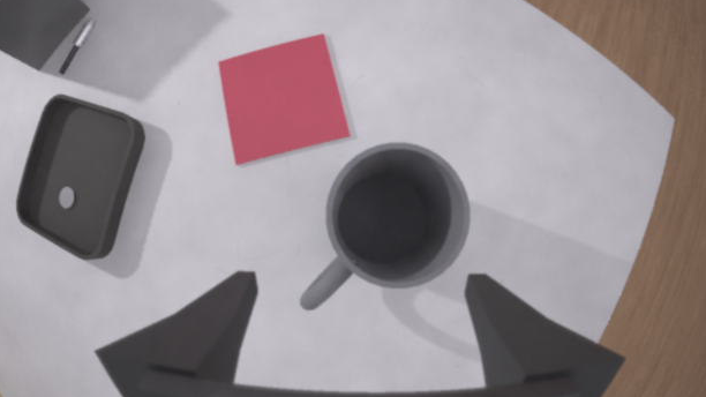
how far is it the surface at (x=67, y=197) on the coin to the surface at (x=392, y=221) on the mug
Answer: 268 mm.
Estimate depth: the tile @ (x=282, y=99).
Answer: 263 mm.
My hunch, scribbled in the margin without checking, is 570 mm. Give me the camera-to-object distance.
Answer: 263 mm.
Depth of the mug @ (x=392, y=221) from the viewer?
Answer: 256 mm.
